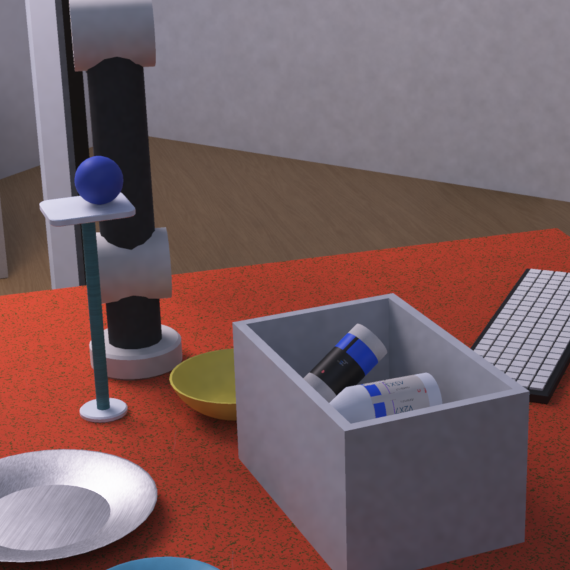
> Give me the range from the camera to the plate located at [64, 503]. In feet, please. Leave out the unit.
5.2
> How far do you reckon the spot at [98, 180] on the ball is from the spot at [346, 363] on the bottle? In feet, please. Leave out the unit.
1.2
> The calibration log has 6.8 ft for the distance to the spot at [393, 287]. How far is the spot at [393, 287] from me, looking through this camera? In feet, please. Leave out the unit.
6.8
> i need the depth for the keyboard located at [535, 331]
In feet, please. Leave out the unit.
6.1
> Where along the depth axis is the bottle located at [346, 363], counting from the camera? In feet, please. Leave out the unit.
4.9
